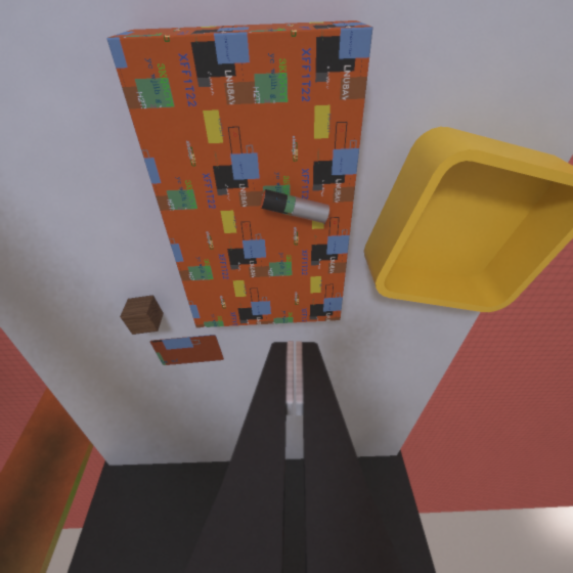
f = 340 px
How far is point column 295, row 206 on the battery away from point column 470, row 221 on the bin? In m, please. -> It comes to 0.195 m.
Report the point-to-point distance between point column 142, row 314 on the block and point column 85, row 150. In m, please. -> They're about 0.165 m apart.
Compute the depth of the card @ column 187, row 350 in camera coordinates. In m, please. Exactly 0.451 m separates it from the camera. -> It's 0.451 m away.
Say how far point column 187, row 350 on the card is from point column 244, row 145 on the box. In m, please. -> 0.302 m
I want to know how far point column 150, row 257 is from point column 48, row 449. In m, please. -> I get 1.206 m.
